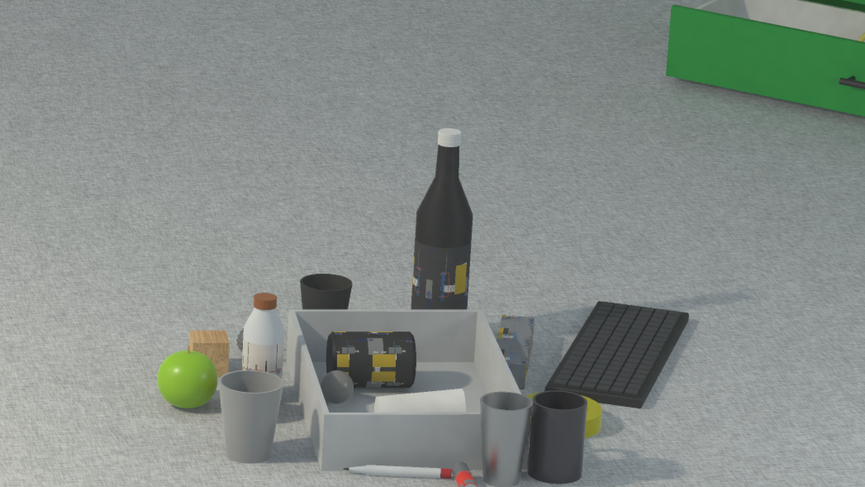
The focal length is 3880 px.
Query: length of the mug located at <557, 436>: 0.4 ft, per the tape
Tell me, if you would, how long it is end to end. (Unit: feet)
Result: The true length of the mug located at <557, 436>, not its pixel size, is 0.4 ft.
